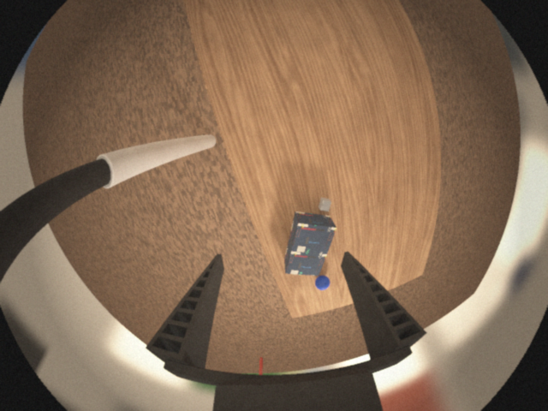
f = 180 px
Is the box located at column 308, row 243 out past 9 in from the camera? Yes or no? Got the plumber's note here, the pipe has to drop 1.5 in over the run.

yes

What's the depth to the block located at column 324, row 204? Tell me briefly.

Roughly 13.6 in from the viewpoint.

